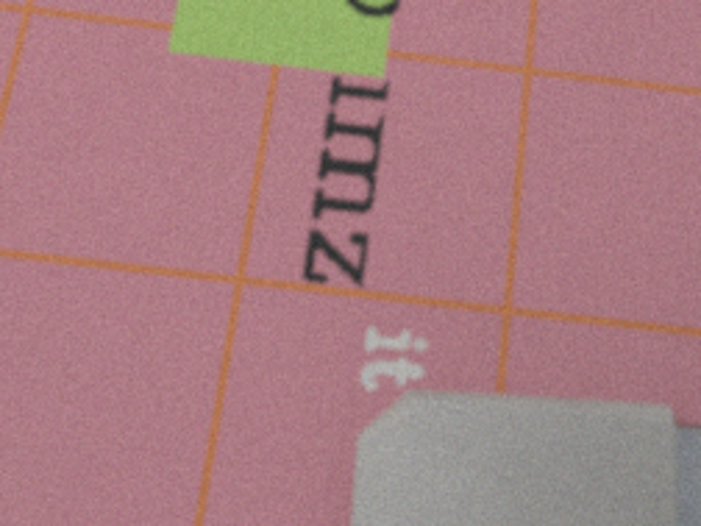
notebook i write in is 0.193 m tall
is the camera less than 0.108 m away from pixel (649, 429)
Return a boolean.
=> False
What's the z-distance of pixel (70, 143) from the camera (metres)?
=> 0.158 m
